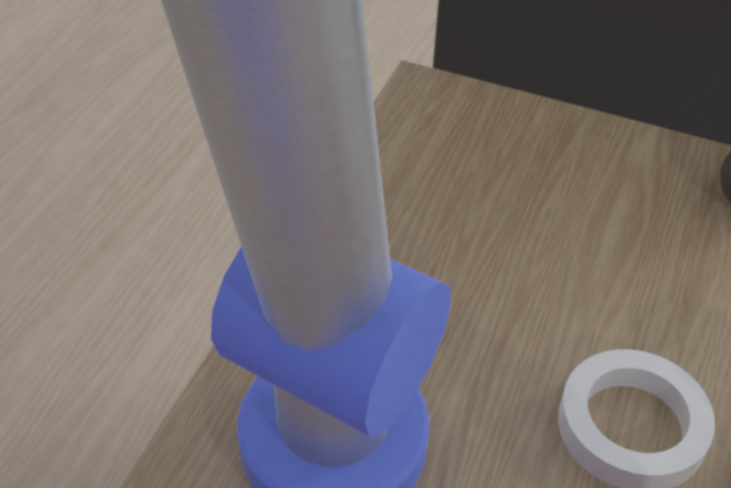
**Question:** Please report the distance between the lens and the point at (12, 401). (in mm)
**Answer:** Around 1702 millimeters.

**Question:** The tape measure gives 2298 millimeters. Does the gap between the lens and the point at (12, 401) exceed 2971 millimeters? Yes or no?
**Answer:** no

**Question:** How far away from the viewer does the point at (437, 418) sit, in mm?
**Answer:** Depth: 1026 millimeters.

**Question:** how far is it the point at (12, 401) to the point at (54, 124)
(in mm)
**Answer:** Straight line: 1011 millimeters.

